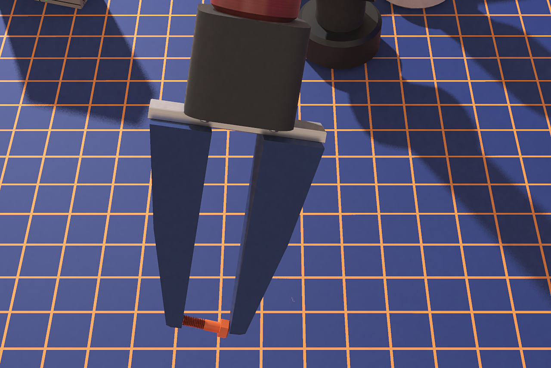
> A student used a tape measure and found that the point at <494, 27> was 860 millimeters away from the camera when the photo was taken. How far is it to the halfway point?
430 millimeters
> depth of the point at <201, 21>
400 millimeters
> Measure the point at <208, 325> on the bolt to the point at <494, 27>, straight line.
512 millimeters
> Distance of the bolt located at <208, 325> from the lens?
456 millimeters
